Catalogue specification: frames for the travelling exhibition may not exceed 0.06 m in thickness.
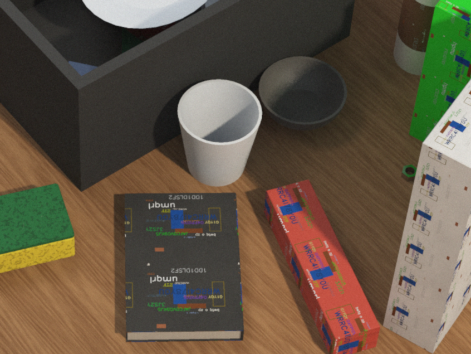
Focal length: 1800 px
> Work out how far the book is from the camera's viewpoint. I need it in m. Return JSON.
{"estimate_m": 1.85}
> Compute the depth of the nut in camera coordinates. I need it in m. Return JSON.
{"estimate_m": 1.97}
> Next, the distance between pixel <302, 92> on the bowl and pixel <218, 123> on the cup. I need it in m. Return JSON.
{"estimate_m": 0.12}
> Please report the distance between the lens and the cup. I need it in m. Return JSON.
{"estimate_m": 1.95}
